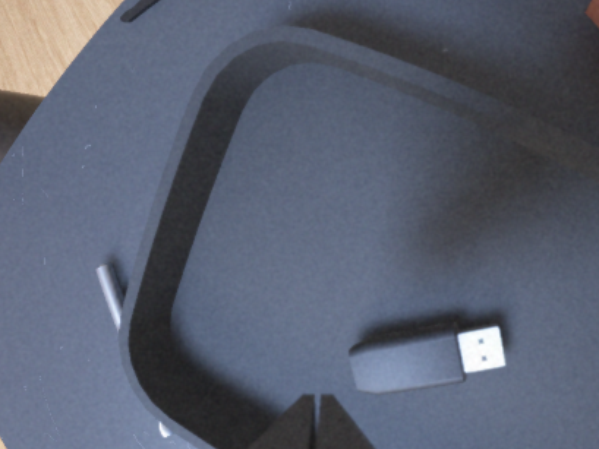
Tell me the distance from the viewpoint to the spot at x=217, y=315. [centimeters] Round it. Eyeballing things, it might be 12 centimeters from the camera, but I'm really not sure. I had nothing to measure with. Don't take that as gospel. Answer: I'd say 17 centimeters.
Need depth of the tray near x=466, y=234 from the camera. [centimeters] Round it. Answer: Maybe 13 centimeters.
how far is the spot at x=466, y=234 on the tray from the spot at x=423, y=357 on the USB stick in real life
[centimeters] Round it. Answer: ~4 centimeters
